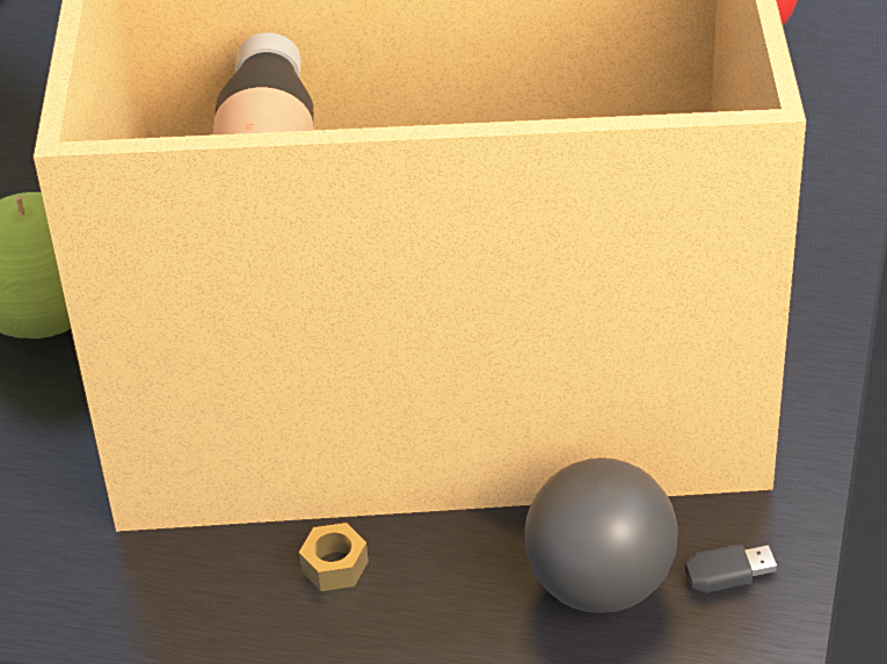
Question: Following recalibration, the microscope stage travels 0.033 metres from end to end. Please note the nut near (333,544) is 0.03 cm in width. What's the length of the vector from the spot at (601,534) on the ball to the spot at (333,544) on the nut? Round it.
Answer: 0.14 metres

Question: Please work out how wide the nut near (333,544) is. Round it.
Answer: That 0.03 cm doesn't fit this picture. I'd estimate 0.03 metres.

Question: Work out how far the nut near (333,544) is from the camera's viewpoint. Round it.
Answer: 0.94 metres

